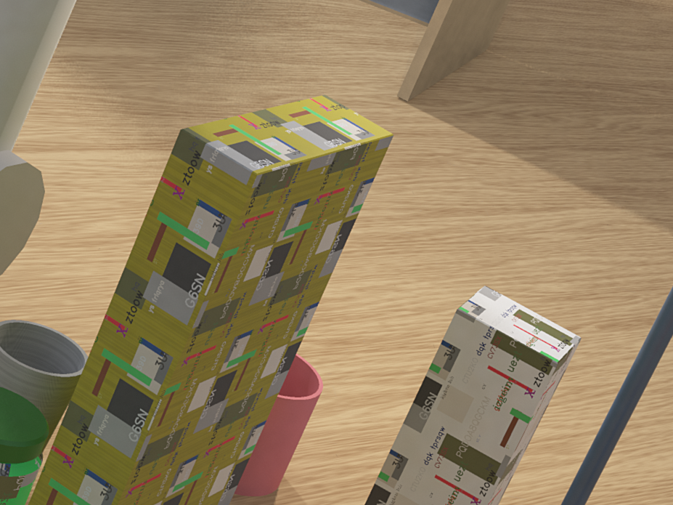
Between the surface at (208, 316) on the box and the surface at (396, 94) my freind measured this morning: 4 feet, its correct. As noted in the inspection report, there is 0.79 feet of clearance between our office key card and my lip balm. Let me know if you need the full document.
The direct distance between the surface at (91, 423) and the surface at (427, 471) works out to 1 foot.
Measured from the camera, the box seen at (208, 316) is 4 feet away.
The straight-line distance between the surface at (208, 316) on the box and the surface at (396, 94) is 4 feet.
